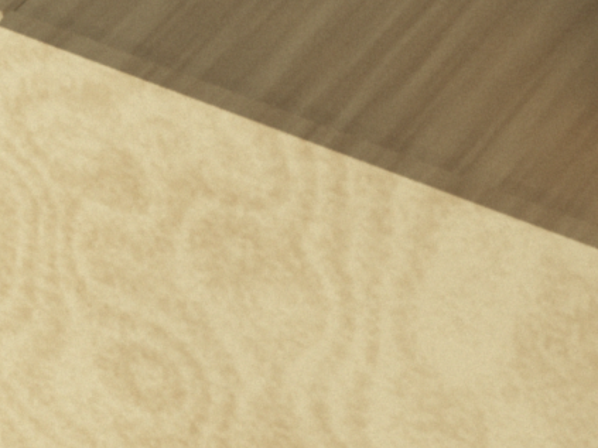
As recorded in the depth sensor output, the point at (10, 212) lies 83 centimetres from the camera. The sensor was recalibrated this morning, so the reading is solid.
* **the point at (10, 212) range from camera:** 83 centimetres
